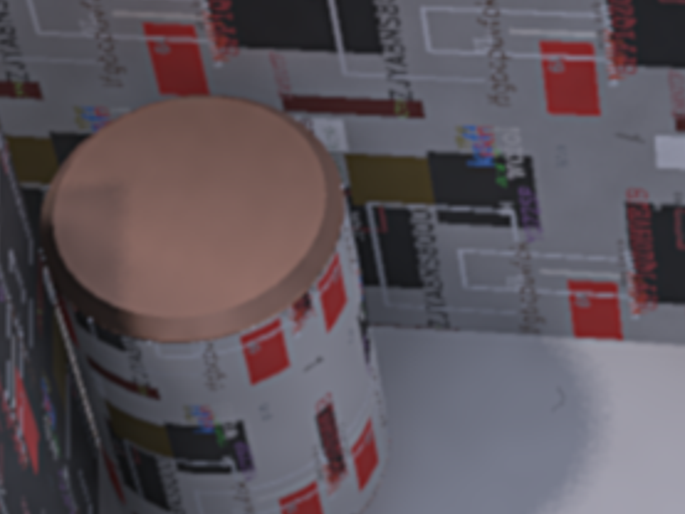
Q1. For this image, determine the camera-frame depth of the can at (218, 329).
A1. About 89.4 cm

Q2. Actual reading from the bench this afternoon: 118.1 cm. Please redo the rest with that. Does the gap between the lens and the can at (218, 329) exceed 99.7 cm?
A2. Yes

